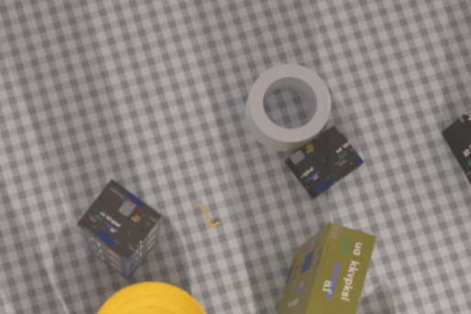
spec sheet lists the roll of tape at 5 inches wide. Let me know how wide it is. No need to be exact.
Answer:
5 inches.
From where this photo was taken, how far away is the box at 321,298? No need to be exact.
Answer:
44 inches.
